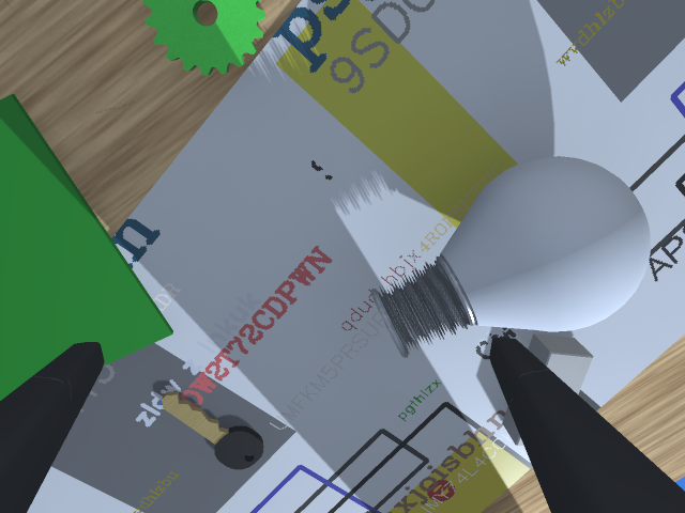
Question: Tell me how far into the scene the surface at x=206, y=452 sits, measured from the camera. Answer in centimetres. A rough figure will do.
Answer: I'd estimate 22 centimetres.

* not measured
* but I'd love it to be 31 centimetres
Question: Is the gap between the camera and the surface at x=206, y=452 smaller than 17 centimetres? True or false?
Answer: false

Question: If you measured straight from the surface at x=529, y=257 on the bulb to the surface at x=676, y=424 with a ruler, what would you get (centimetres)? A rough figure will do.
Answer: I'd say 16 centimetres.

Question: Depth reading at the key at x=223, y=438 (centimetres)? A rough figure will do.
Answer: Around 21 centimetres.

